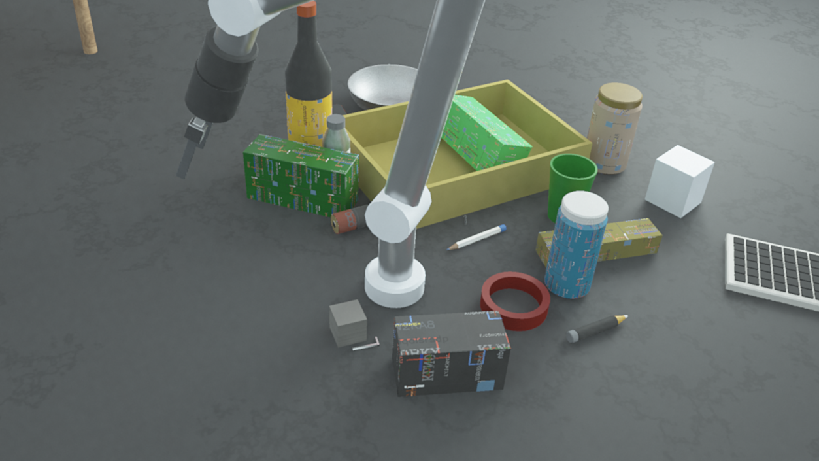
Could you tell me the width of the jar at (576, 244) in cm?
Close to 6.6 centimeters.
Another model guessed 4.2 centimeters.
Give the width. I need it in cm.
I'd estimate 6.6 centimeters.
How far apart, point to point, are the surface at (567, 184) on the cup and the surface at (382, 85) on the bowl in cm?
Around 53.6 centimeters, point to point.
